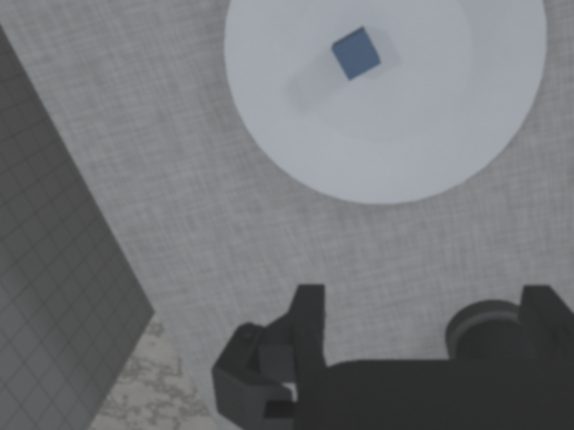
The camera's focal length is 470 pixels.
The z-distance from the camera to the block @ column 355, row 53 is 0.32 meters.
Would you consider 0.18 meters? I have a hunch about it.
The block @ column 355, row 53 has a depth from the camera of 0.32 meters.
